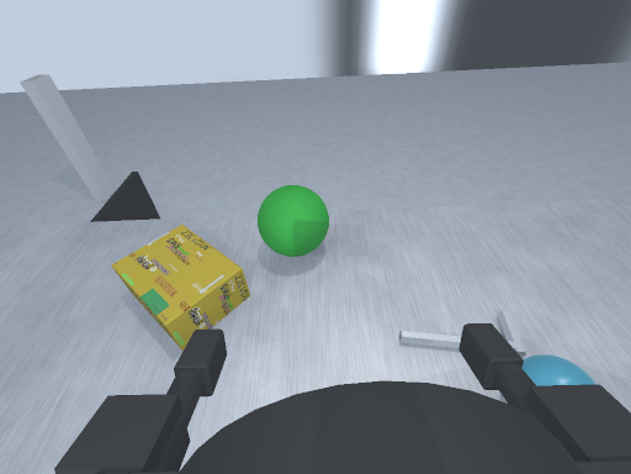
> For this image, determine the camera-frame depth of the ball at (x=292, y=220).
Depth: 24.9 cm.
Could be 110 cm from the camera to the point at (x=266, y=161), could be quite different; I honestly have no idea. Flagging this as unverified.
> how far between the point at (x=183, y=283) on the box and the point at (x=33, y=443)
I'd say 12.5 cm.
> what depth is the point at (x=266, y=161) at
I'd say 238.4 cm.
